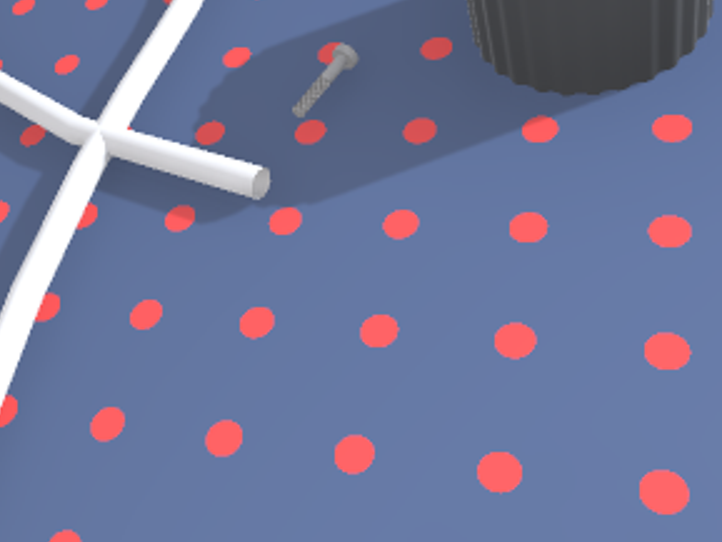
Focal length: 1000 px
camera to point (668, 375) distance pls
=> Approximately 16.6 cm.
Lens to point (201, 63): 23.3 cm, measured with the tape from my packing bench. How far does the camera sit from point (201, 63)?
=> 23.3 cm.
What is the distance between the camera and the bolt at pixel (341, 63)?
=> Approximately 21.7 cm.
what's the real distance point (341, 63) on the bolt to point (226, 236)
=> Approximately 4.7 cm.
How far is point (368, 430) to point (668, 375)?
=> Approximately 4.8 cm.
